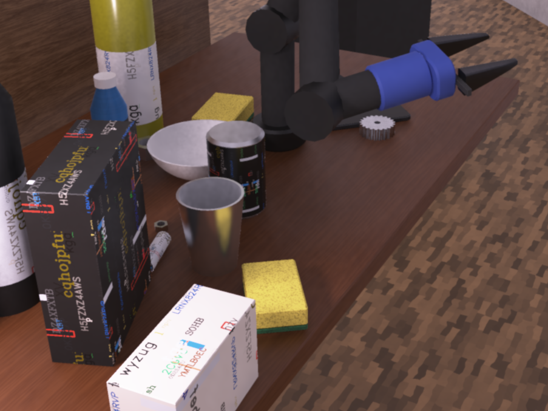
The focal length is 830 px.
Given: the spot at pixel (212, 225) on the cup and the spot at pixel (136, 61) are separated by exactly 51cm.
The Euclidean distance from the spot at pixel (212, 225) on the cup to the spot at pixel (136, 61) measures 51cm.
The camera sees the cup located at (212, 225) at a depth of 124cm.
